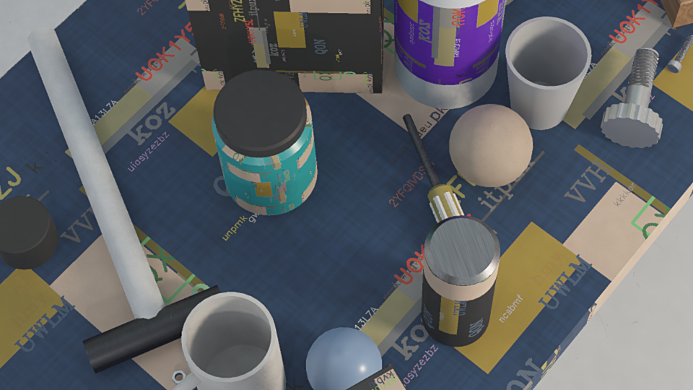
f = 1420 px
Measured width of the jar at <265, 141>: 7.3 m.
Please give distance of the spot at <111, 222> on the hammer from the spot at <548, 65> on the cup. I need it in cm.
37.9 centimeters.
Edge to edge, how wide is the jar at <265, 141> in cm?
7.3 m can't be right. It looks like about 7.3 centimeters.
